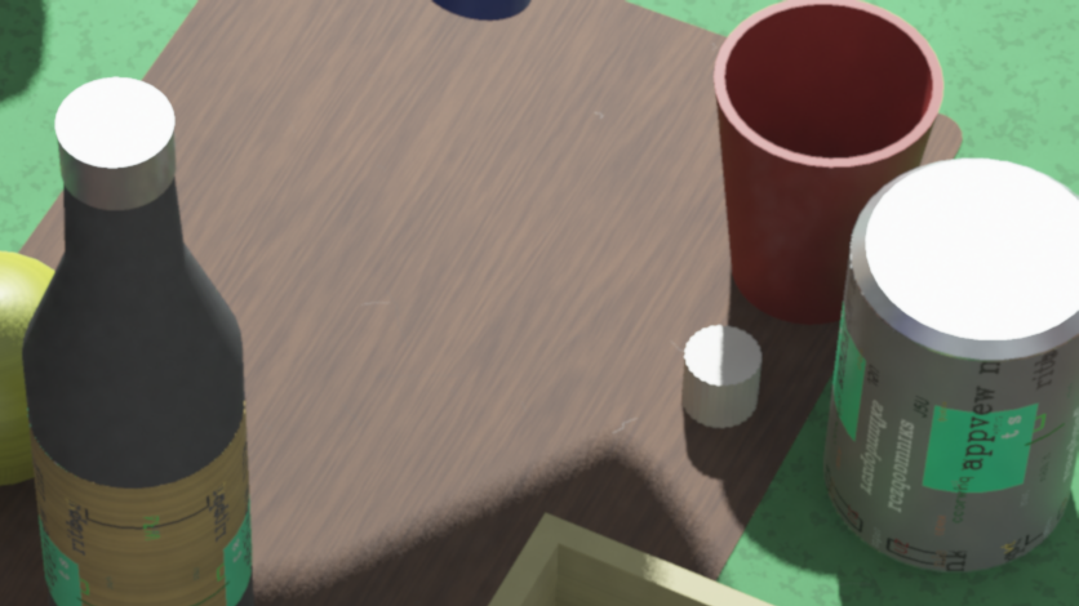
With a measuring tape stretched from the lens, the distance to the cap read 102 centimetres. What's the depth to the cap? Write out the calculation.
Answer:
Depth: about 102.0 cm (as stated)
There's nothing to calculate: the depth is 102.0 cm.
